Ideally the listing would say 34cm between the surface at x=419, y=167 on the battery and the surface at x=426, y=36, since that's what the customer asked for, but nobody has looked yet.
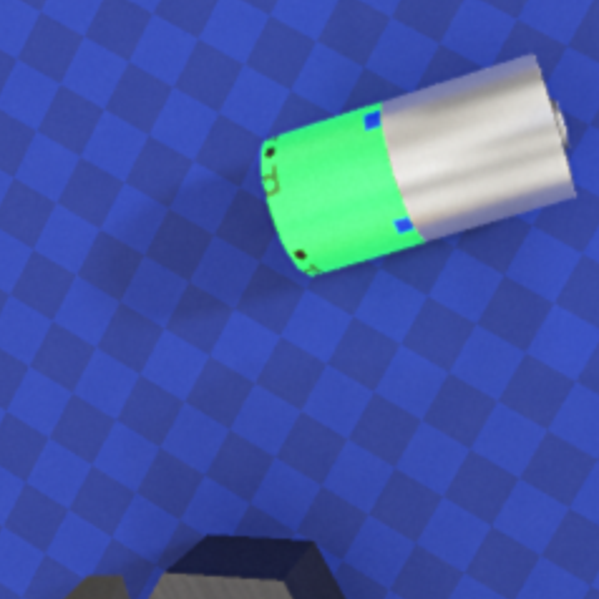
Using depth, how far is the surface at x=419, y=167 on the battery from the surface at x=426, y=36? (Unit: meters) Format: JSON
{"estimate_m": 0.038}

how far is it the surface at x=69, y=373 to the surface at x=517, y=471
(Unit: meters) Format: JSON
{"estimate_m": 0.094}

